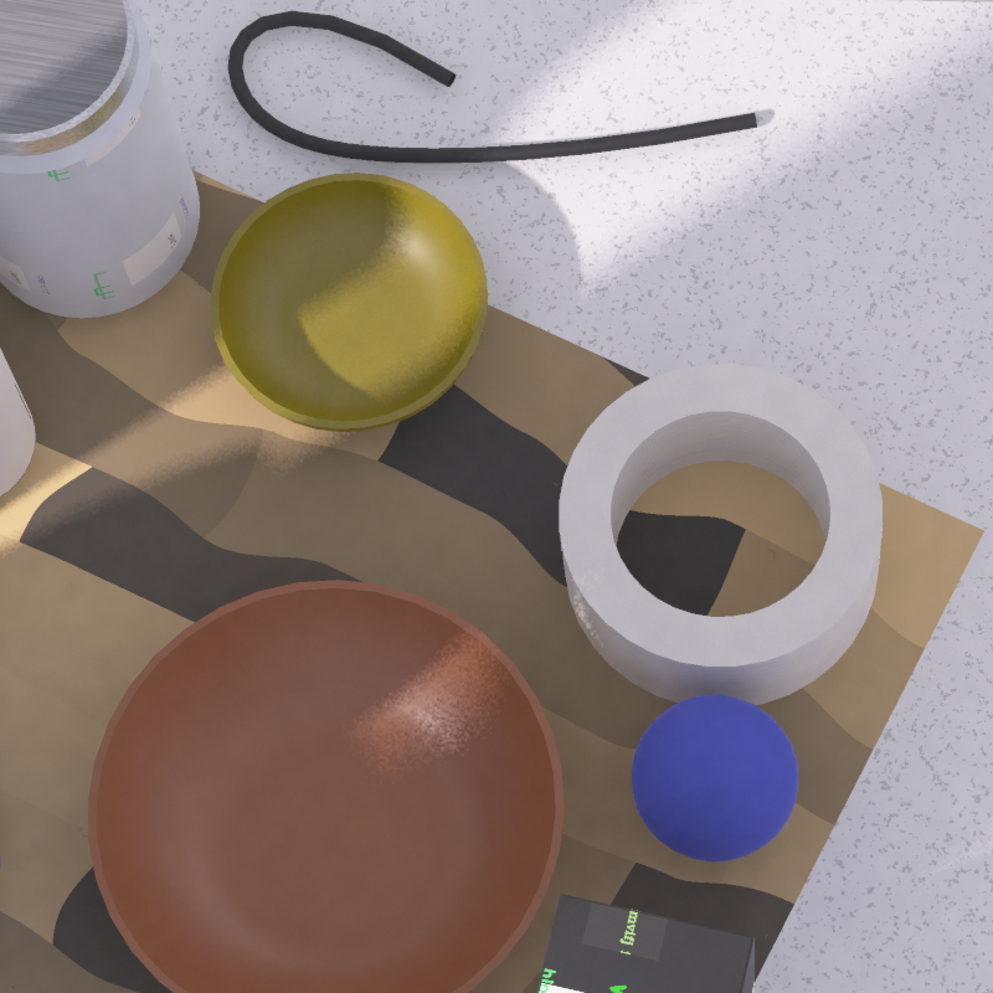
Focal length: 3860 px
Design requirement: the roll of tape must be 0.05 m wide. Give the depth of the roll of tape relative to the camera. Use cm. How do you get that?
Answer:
Physical size ≈ 11.1 cm
Edge pixels: (560, 534), (881, 534)
Size in the image = 881 − 560 = 321 px
Depth = focal length × physical size ÷ size in the image = 3860 × 11.1 ÷ 321 = 133.5 cm
